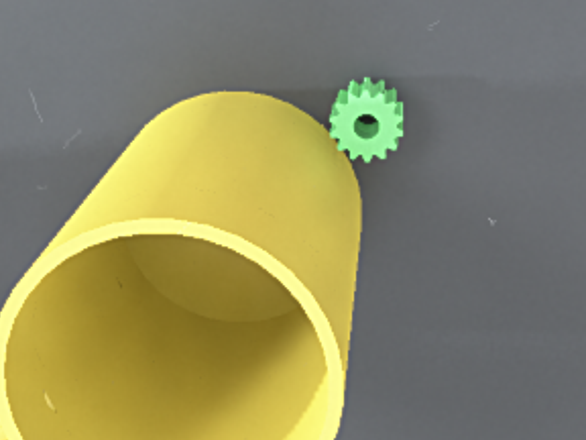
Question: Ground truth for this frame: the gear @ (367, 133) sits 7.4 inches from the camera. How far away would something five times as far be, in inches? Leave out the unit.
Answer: 37

